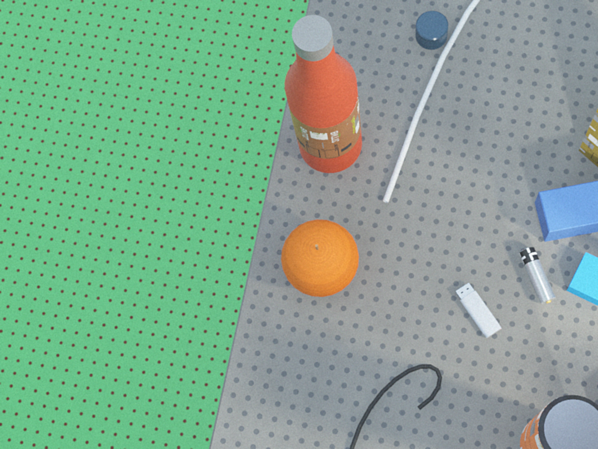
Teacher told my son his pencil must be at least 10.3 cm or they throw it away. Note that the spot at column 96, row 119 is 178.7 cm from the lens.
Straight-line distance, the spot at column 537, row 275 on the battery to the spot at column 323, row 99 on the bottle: 25.7 cm.
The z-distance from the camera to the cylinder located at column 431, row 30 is 102.4 cm.
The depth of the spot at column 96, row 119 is 178.7 cm.
